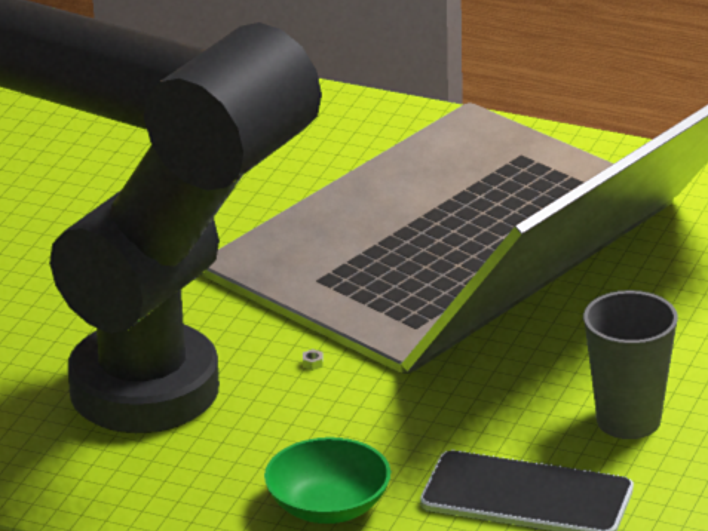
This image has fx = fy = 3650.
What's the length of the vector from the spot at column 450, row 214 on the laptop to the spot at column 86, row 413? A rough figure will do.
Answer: approx 41 cm
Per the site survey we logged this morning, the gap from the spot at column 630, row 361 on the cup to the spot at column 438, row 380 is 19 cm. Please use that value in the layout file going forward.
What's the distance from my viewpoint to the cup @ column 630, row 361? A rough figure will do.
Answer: 276 cm from the camera.
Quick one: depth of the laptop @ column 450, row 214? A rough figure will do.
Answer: It's 307 cm away.
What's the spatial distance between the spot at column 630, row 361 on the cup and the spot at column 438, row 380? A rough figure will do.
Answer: I get 19 cm.
